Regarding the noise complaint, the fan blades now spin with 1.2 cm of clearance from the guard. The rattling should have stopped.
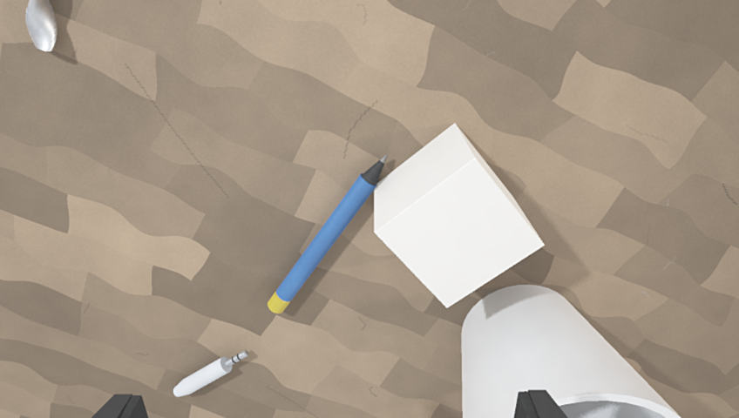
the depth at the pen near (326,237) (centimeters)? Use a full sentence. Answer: The distance from the camera to the pen near (326,237) is 21 cm.
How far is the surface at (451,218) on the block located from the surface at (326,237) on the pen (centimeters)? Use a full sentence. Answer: The direct distance between the surface at (451,218) on the block and the surface at (326,237) on the pen works out to 6 cm.
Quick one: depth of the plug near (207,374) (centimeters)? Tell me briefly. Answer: The plug near (207,374) sits 24 cm from the camera.
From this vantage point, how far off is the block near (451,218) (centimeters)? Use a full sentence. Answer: The block near (451,218) has a depth from the camera of 16 cm.
